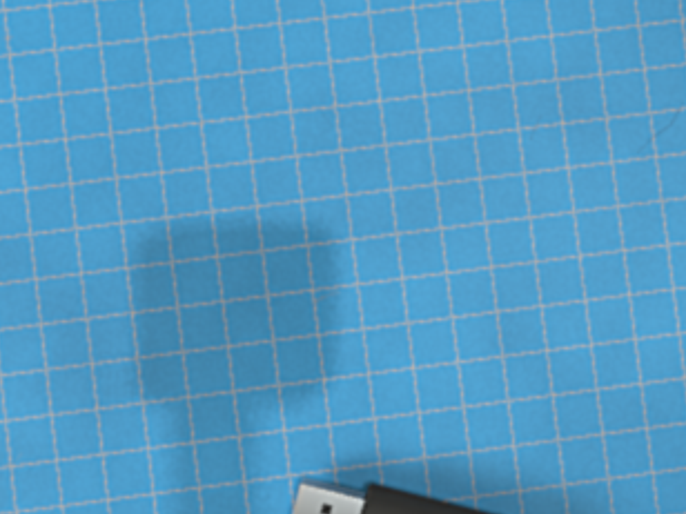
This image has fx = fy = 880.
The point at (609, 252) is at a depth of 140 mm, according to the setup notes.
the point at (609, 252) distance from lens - 140 mm
